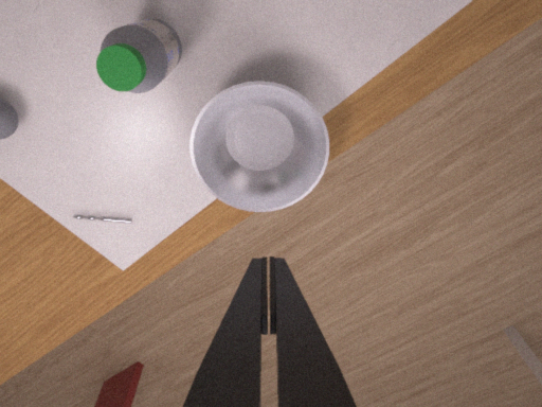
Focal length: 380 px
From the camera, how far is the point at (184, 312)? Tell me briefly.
Depth: 155.6 cm.

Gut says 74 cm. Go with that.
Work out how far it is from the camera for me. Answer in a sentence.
The depth is 155.6 cm.

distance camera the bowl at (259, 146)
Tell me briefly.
Maybe 39.7 cm.

